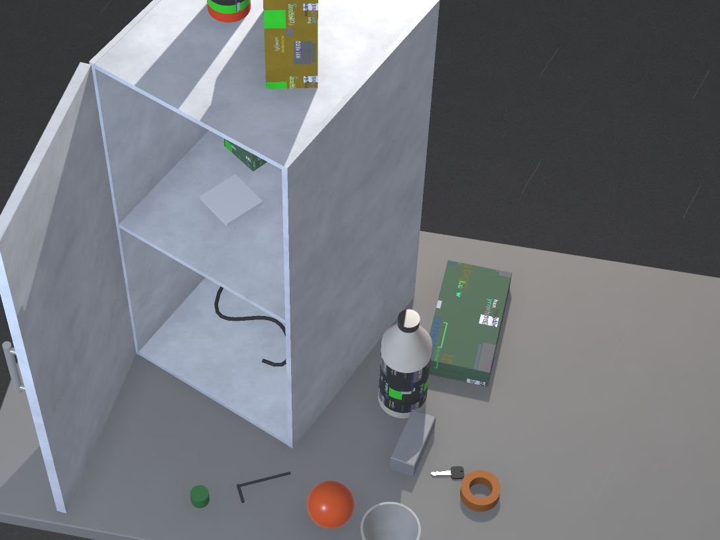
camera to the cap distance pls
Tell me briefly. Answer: 2.3 meters.
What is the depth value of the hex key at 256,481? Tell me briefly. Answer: Its depth is about 2.33 meters.
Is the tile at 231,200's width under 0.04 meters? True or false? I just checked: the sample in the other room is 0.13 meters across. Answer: false
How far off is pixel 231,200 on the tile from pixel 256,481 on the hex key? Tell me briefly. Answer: It comes to 0.4 meters.
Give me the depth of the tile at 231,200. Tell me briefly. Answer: The depth is 2.22 meters.
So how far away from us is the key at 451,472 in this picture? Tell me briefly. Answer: 2.34 meters from the camera.
